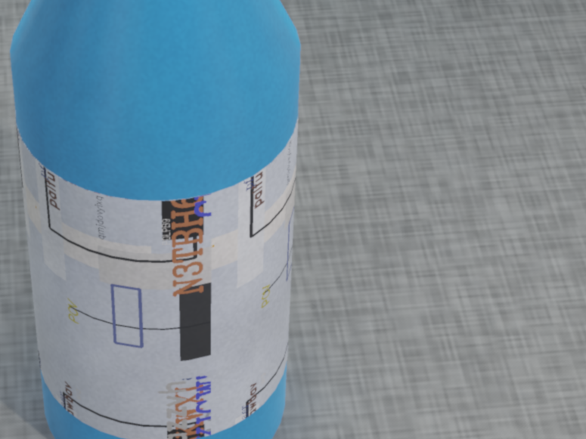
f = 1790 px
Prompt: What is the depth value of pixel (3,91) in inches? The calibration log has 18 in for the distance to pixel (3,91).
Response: 18 in

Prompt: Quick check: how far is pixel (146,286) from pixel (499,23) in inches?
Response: 7.5 in

